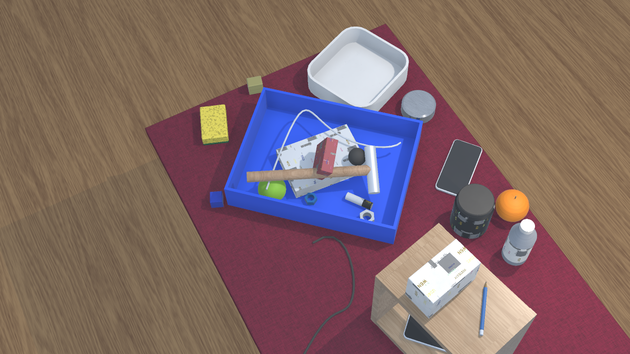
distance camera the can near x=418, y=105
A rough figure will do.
The can near x=418, y=105 sits about 2 metres away.
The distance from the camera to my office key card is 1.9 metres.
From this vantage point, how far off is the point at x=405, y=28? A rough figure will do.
3 metres.
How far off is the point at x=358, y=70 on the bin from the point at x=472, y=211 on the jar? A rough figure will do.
Around 0.5 metres, point to point.
